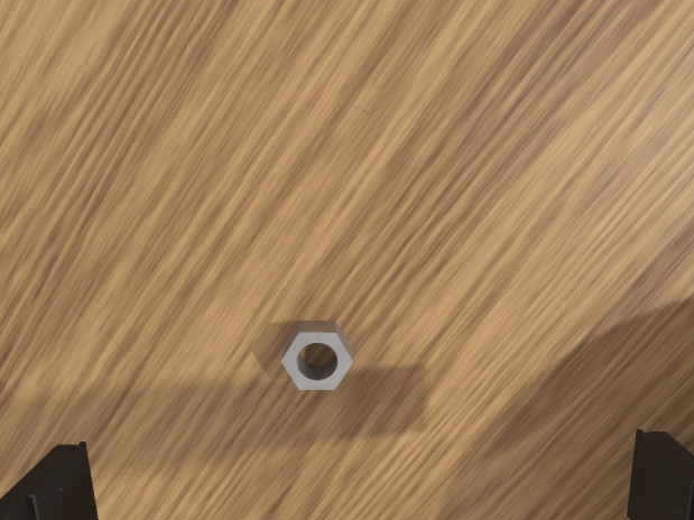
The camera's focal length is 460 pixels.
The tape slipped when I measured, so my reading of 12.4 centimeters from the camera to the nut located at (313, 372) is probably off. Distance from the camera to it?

About 12.3 centimeters.

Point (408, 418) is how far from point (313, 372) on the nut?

Somewhere around 3.2 centimeters.

